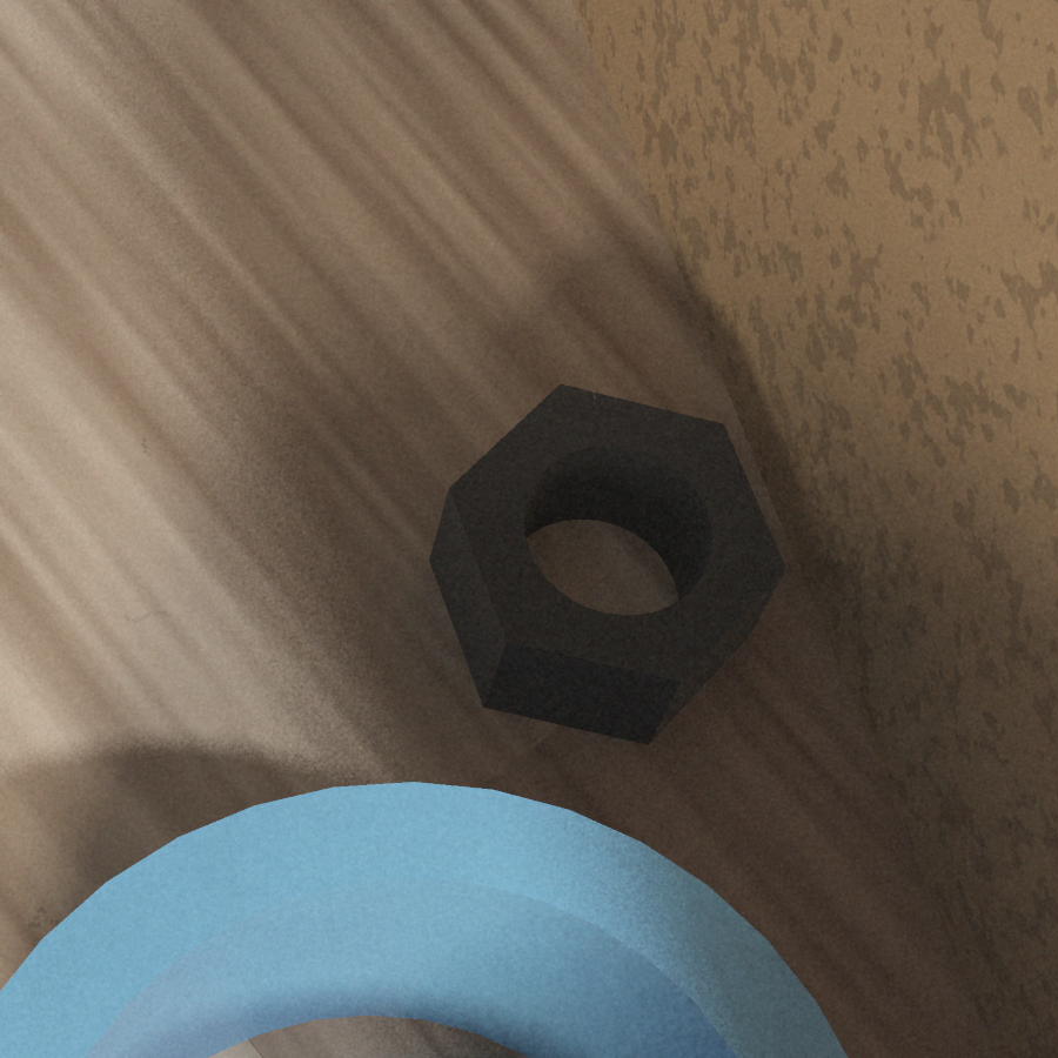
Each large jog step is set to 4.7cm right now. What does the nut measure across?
4.3cm
